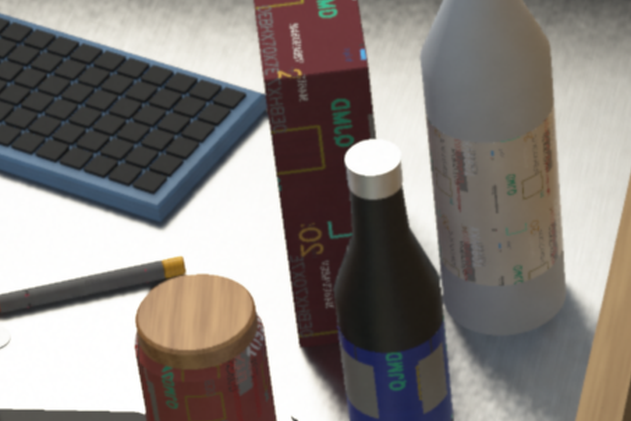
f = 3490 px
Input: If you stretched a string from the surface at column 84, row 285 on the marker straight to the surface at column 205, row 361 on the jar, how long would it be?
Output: about 21 centimeters
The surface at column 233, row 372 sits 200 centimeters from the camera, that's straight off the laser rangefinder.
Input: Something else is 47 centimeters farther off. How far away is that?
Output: 247 centimeters
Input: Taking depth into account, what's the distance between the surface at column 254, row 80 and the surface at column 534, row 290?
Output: about 32 centimeters
